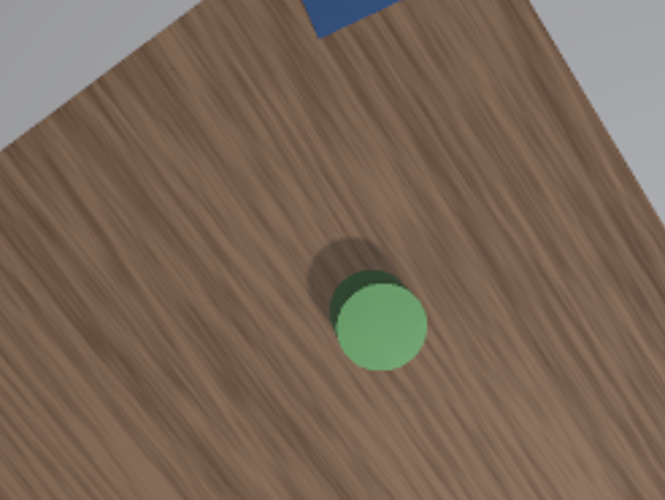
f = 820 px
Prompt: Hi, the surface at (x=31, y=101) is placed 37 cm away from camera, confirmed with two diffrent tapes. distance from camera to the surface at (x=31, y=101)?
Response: 37 cm

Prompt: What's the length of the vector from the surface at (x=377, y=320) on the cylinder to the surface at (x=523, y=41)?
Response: 14.4 cm

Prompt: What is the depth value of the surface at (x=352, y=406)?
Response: 41.2 cm

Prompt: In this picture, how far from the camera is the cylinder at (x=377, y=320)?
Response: 37.2 cm

